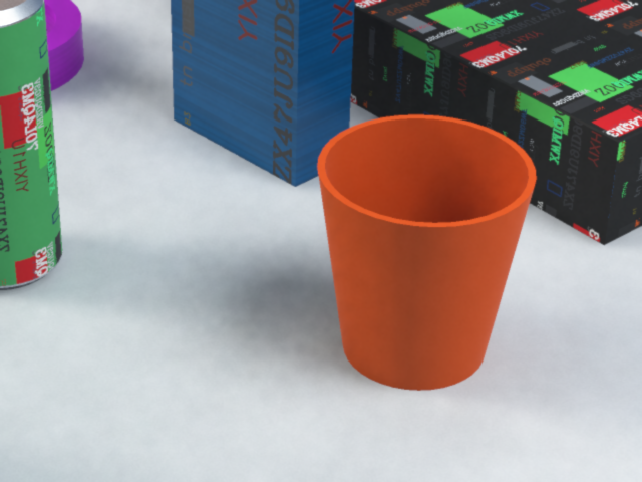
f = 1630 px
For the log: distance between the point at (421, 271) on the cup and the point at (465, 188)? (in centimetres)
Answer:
7.4cm.
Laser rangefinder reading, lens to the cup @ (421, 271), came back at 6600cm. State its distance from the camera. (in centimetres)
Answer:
About 62.9cm, going by the photo. Is 6600cm a typo?
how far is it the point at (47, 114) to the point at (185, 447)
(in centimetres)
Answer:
15.9cm.
